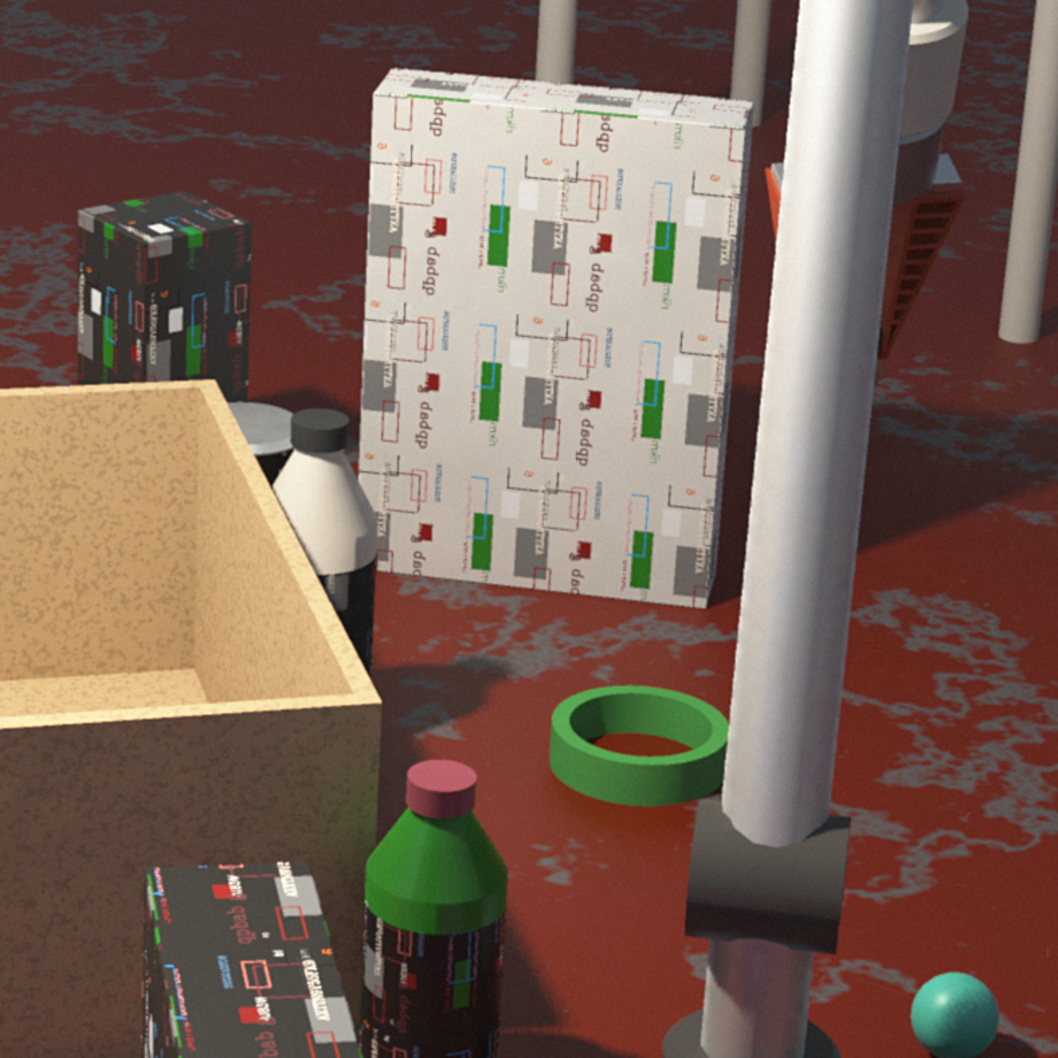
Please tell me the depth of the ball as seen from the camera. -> 1.59 metres
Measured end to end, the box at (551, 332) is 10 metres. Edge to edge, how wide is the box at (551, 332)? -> 0.21 metres
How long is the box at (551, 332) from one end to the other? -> That 10 metres doesn't fit this picture. I'd estimate 0.3 metres.
